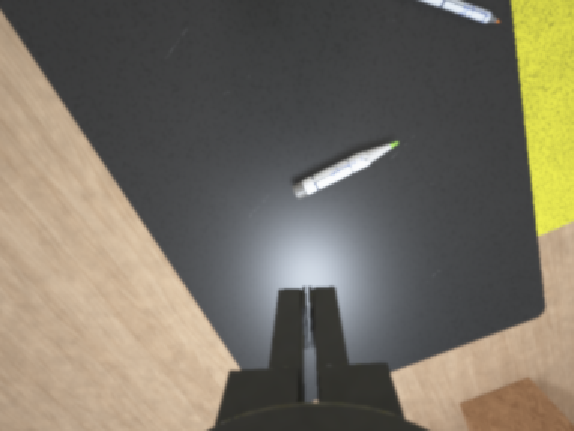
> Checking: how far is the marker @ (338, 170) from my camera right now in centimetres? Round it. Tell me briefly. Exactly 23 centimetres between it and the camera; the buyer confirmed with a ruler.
The depth of the marker @ (338, 170) is 23 centimetres.
